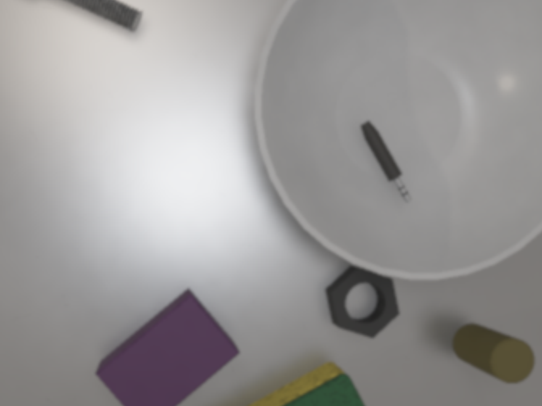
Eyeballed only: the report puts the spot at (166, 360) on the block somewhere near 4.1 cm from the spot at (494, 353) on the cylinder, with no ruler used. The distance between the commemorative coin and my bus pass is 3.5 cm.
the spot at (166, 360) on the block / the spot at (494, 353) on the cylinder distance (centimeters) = 15.3
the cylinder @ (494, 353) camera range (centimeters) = 37.9
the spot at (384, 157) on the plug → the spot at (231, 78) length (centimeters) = 8.7
